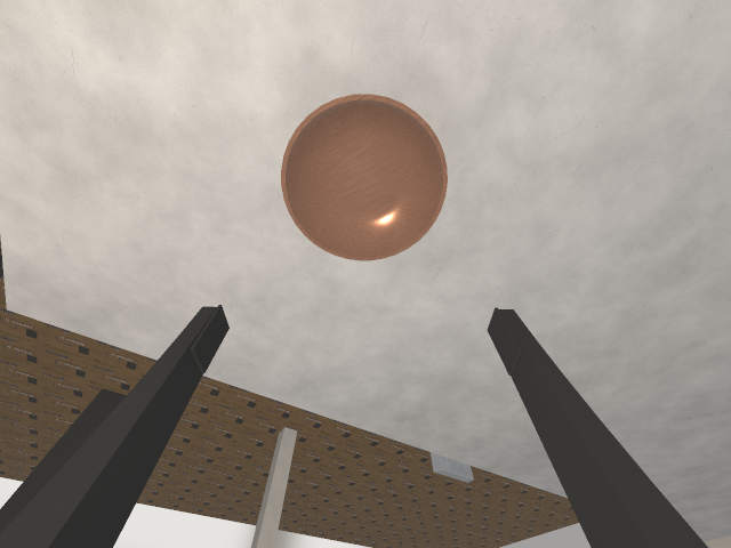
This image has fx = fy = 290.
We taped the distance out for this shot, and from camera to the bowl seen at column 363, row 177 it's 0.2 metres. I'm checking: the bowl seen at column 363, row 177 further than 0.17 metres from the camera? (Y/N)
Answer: Y
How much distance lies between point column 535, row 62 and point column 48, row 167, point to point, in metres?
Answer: 0.324 metres
